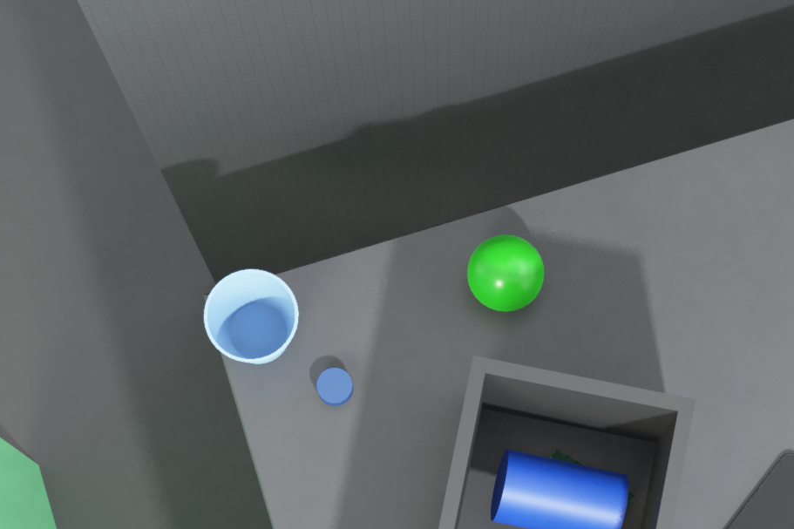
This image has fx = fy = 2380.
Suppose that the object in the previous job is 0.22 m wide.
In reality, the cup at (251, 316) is 0.09 m wide.
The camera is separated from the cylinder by 2.3 m.
